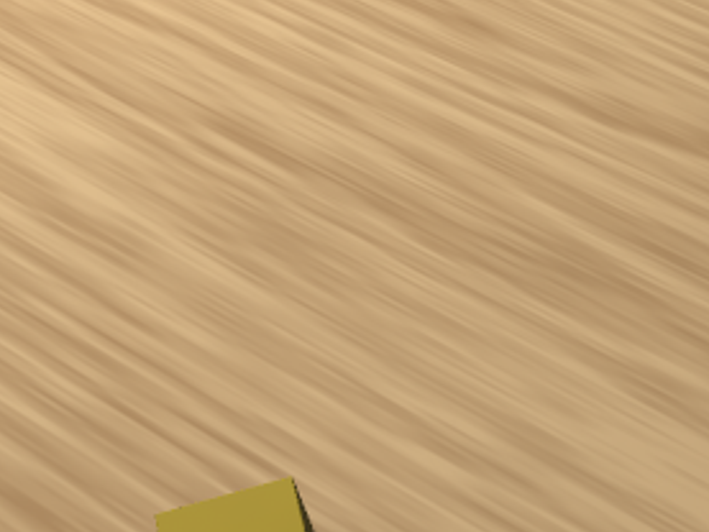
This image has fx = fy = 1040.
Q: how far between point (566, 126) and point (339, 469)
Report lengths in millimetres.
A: Roughly 226 millimeters.
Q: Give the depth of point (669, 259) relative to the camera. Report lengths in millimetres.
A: Roughly 499 millimeters.
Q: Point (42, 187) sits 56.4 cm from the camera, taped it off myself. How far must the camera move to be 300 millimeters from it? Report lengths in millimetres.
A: 264 millimeters.
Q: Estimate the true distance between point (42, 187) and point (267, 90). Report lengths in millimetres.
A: Roughly 126 millimeters.
